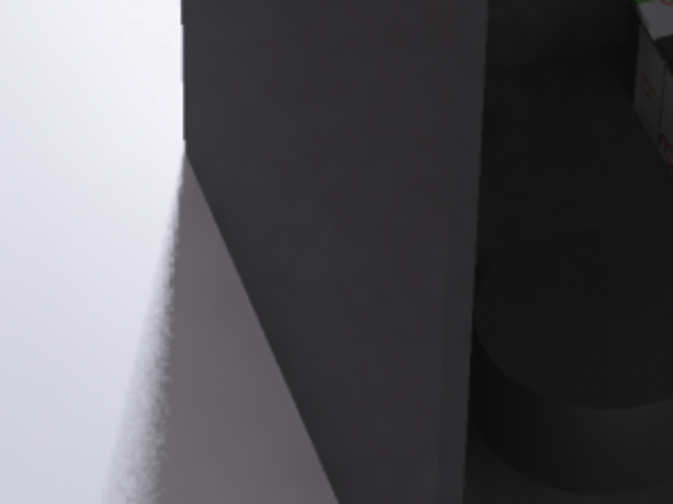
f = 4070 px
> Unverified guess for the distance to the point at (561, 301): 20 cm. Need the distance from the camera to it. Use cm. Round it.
~82 cm
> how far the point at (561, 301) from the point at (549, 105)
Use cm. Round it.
~9 cm
